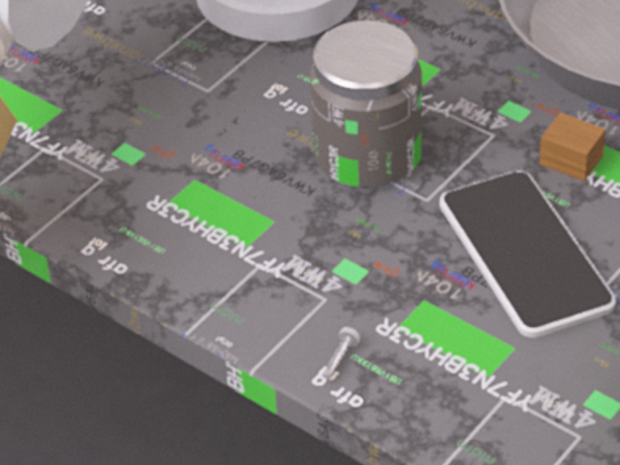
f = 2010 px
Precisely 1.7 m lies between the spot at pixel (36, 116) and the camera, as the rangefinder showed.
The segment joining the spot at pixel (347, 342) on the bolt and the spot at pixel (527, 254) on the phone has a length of 0.17 m.
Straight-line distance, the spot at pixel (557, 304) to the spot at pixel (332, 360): 0.18 m.
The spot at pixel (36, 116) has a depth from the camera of 1.7 m.
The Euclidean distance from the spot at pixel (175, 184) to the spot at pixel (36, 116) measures 0.15 m.
